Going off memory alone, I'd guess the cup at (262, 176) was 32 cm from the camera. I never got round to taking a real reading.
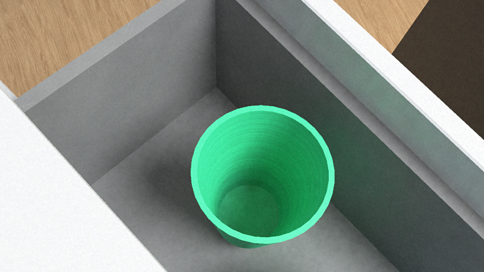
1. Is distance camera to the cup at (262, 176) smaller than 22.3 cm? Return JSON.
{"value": false}
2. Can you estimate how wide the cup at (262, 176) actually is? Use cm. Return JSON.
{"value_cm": 7.2}
